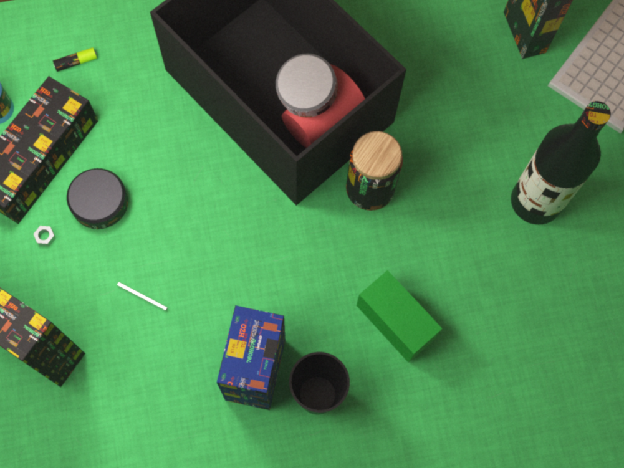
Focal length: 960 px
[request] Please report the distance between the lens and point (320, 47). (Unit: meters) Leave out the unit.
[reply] 1.47
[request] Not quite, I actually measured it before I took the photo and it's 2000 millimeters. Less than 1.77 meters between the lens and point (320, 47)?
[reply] No.
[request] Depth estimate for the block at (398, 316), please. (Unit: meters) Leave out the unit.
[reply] 1.77
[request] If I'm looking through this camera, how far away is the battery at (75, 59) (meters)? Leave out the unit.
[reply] 1.99
